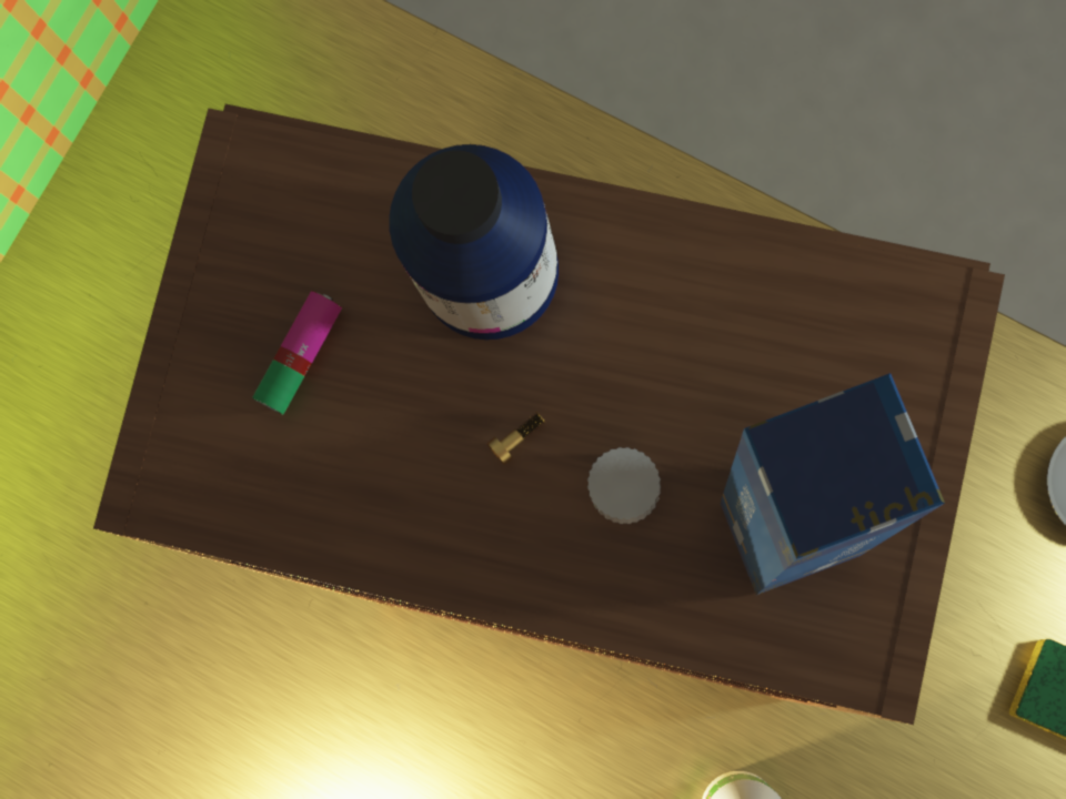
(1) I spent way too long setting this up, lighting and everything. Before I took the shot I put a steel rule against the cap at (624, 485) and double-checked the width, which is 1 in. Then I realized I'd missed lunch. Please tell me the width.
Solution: 1 in
